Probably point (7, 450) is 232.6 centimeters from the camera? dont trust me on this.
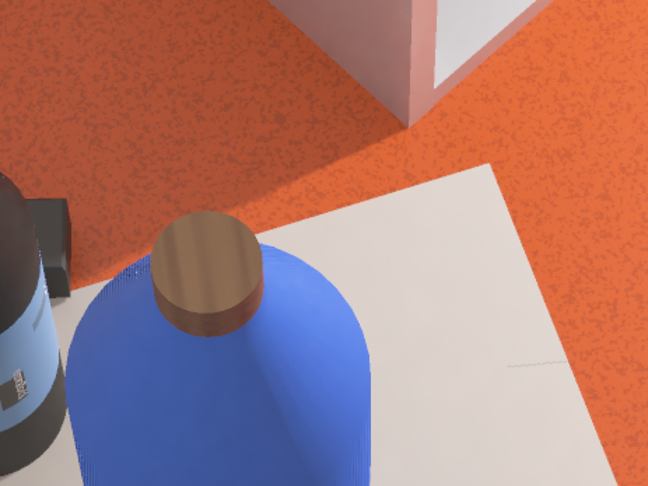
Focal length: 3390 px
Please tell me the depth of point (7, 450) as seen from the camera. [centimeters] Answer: Maybe 119.1 centimeters.
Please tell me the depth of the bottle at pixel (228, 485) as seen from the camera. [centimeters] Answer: Its depth is about 94.7 centimeters.
